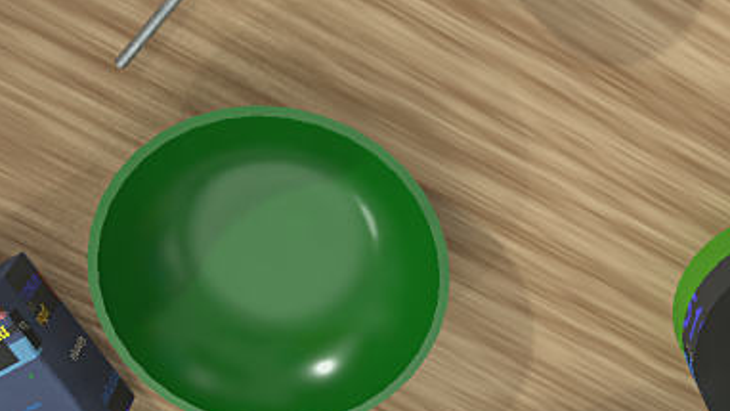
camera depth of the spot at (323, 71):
13 inches
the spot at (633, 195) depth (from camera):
14 inches
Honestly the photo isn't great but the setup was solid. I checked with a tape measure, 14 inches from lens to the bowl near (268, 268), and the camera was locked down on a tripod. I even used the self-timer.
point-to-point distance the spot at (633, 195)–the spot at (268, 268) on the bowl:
5 inches
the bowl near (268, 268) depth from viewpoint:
14 inches
